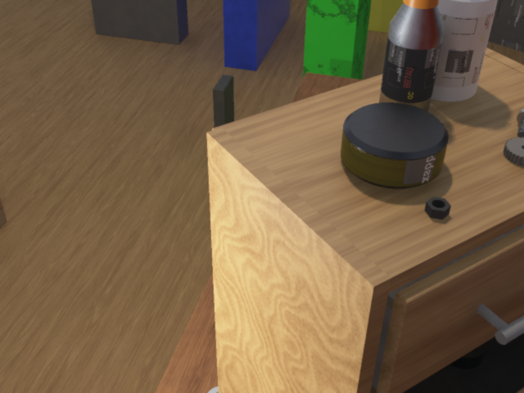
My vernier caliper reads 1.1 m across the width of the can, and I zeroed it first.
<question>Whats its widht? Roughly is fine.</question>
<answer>I think there's been a mix-up: it looks like 0.08 m, not 1.1 m.</answer>
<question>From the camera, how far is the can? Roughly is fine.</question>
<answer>Close to 0.52 m.</answer>
